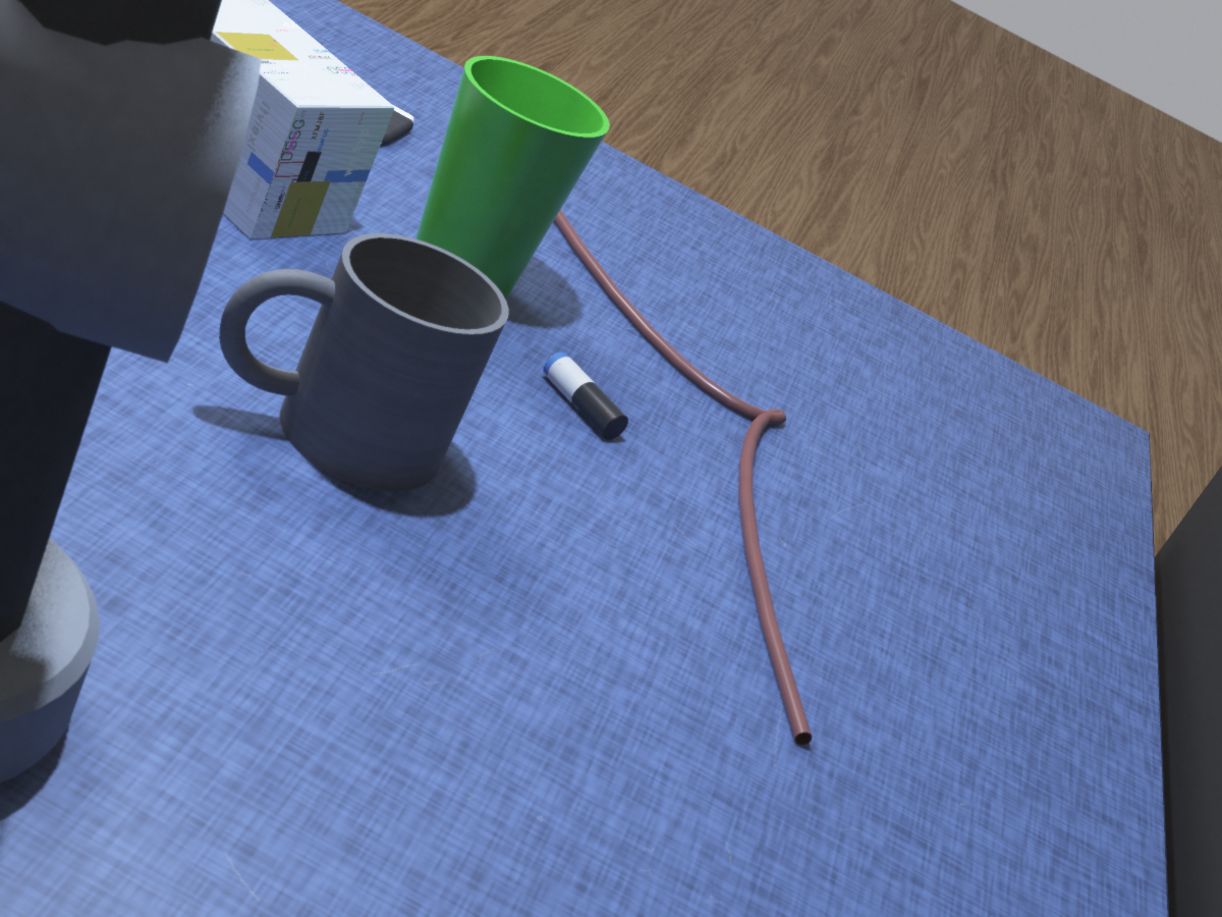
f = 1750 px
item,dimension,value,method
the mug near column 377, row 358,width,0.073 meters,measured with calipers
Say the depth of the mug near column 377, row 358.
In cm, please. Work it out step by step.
Actual size = 7.3 cm (given)
Edges: (235, 292), (469, 399)
Size in pixels = sqrt((469 - 235)^2 + (399 - 292)^2) = 257 px
Depth = focal length * actual size / size in pixels = 1750 * 7.3 / 257 = 49.7 cm
